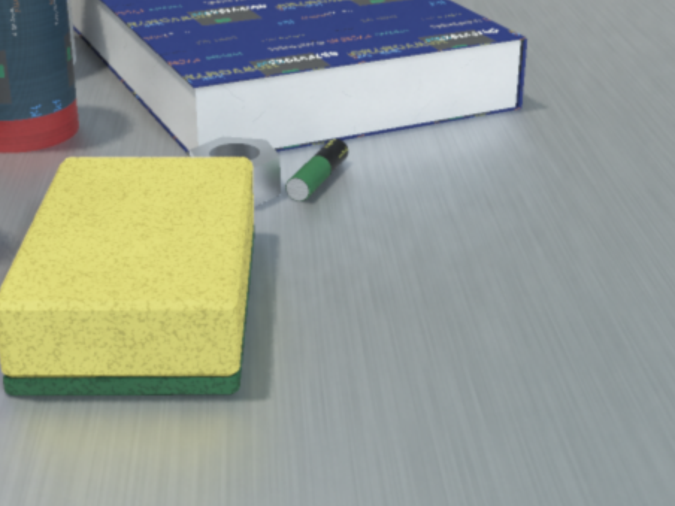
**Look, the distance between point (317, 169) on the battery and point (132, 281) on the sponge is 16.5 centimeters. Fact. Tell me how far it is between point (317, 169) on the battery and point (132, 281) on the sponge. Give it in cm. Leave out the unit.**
16.5

